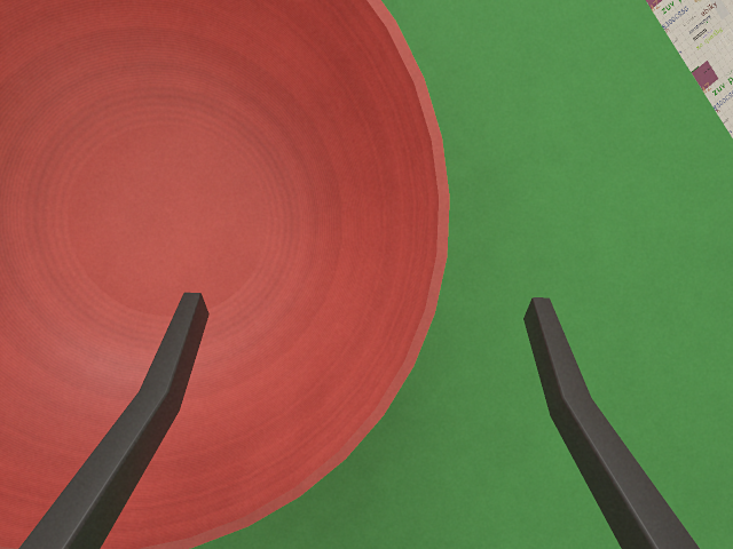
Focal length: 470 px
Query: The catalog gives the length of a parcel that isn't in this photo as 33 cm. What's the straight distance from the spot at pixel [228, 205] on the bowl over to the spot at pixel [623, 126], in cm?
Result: 17
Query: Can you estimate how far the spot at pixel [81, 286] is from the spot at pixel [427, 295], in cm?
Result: 13.4
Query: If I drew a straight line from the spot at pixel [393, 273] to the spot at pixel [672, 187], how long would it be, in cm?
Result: 14.5
